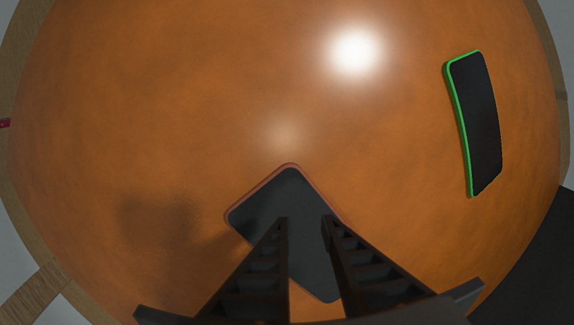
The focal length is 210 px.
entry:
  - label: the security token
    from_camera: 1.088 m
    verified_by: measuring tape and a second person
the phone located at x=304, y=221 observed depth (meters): 0.157
